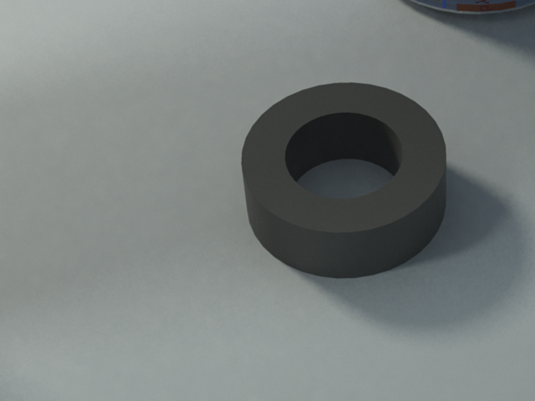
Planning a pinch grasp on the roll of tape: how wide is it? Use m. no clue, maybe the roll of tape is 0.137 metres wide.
About 0.054 metres.
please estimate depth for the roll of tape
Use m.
I'd say 0.447 metres.
